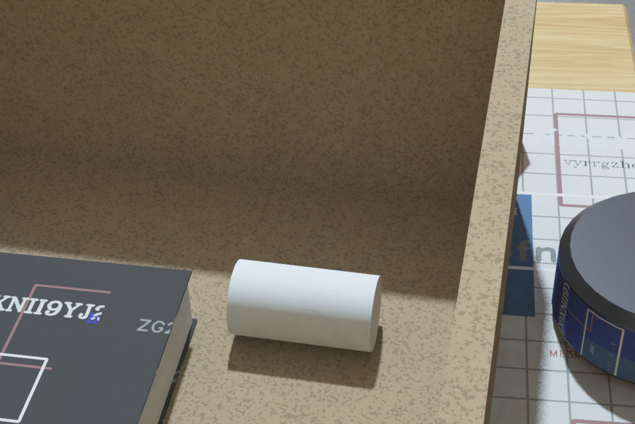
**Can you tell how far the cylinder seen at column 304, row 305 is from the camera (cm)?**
47.2

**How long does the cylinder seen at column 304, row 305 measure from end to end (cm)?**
5.9

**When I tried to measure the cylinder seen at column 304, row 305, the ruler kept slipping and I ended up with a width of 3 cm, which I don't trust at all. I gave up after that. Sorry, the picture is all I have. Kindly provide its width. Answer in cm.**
2.9

